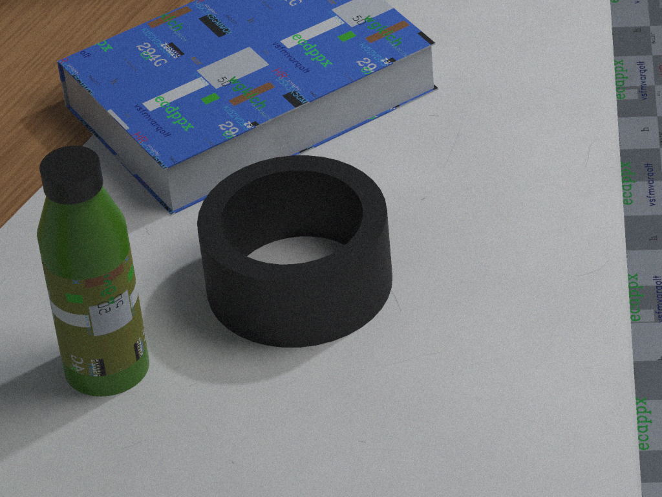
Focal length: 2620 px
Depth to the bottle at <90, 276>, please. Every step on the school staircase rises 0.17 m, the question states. approx. 1.32 m
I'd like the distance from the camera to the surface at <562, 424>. approx. 1.33 m
